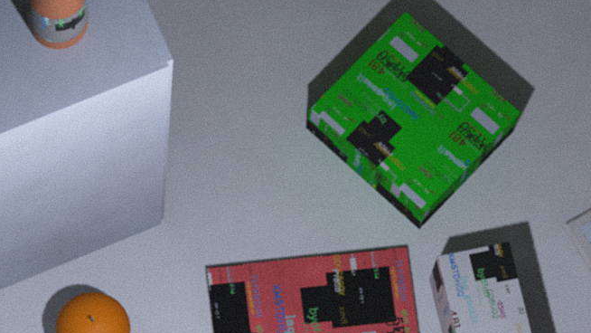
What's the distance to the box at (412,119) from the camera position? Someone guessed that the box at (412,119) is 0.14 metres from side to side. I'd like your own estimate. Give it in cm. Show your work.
Actual span: about 13.9 cm
Opposite edges: (352, 65), (472, 173)
Span in the image = sqrt((472 - 352)^2 + (173 - 65)^2) = 161 px
Focal length: about 3170 px
Depth = focal length * actual span / span in the image = 3170 * 13.9 / 161 = 273.7 cm
